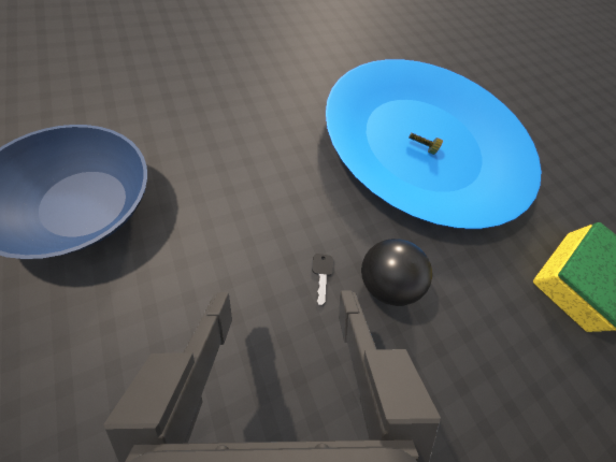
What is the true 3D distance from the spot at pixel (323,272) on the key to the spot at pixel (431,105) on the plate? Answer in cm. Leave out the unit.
30

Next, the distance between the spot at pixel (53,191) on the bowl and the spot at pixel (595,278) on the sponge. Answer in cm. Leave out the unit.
51.1

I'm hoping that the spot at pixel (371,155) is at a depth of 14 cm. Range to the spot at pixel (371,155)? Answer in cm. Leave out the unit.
30.6

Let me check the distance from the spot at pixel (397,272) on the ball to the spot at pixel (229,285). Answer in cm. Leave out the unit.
14

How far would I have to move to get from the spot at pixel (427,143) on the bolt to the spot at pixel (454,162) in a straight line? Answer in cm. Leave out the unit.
4.4

